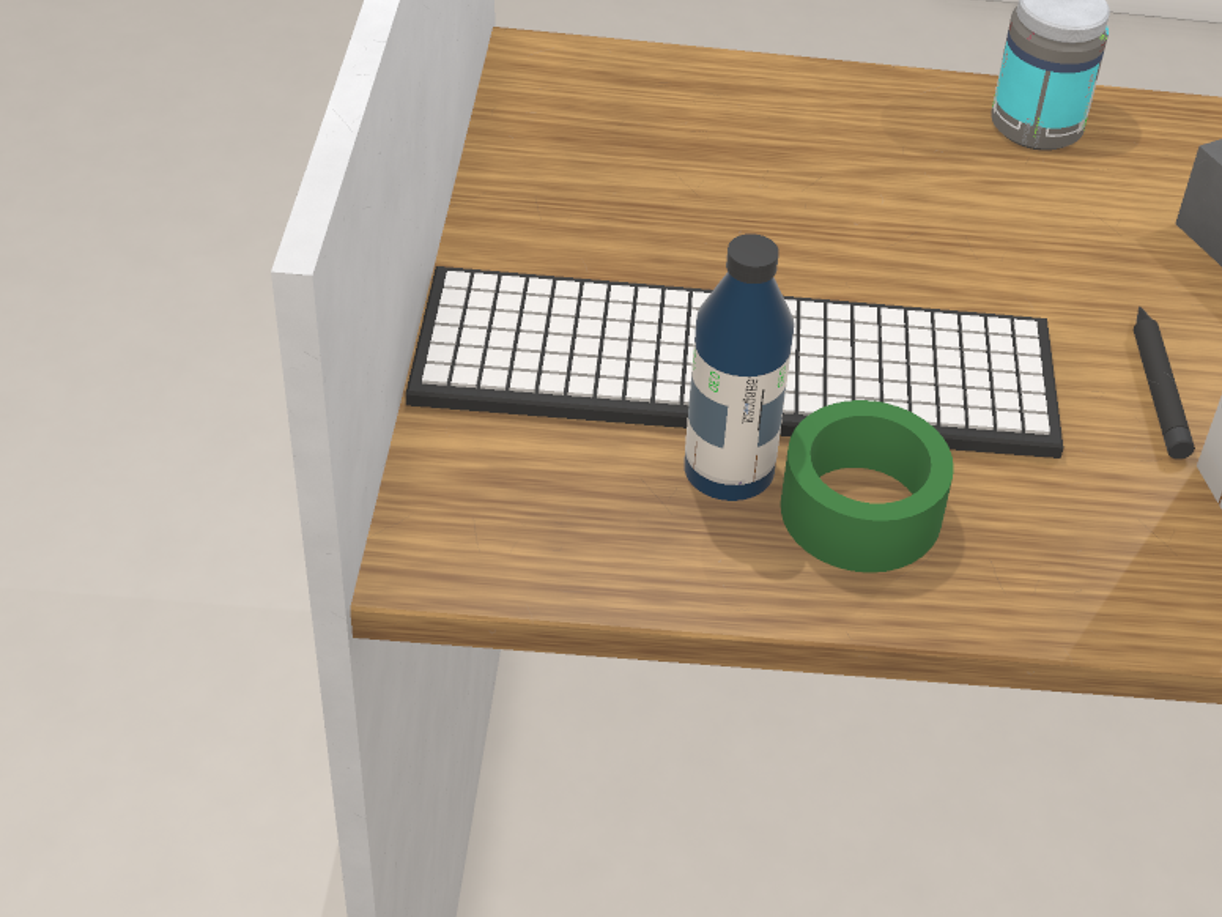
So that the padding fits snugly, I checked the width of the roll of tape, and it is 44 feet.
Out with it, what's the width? Roughly 0.3 feet. The 44 feet figure must have the wrong number or unit.
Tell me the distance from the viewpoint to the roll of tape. 4 feet
